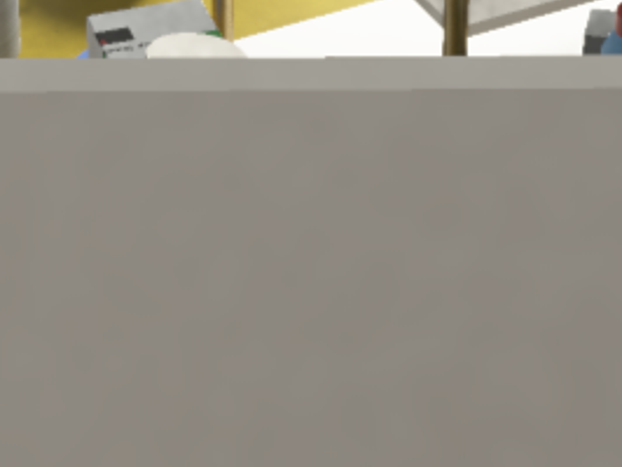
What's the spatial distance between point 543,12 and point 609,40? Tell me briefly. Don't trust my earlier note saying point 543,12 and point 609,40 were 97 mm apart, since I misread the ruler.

Around 169 mm, point to point.

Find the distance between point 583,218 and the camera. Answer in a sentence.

It's 1077 mm away.

